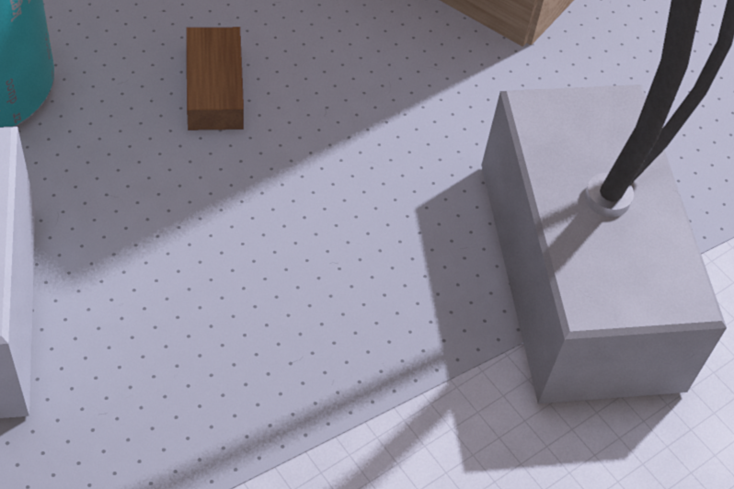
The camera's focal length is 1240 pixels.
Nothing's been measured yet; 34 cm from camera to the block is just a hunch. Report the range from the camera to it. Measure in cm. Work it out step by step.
Real span ≈ 2.4 cm
Endpoints: (187, 78), (242, 78)
Span in pixels = 242 − 187 = 55 px
Distance = focal length × real span / span in pixels = 1240 × 2.4 / 55 = 54.1 cm
